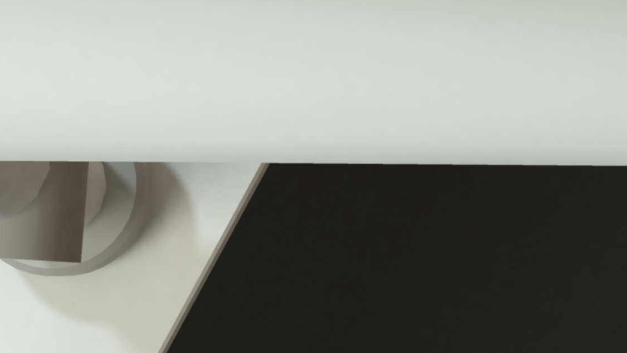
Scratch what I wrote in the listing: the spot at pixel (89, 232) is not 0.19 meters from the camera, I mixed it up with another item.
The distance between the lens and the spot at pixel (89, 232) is 0.58 meters.
